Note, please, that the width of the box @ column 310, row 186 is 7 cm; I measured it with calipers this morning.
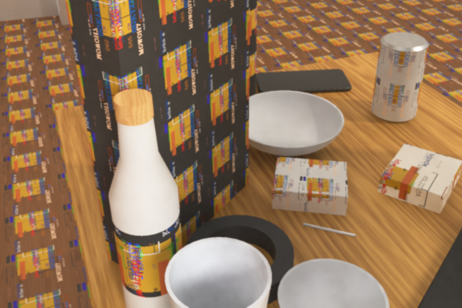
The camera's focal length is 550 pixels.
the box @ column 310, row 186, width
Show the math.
Real span = 7.0 cm (given)
So the width is 7.0 cm.
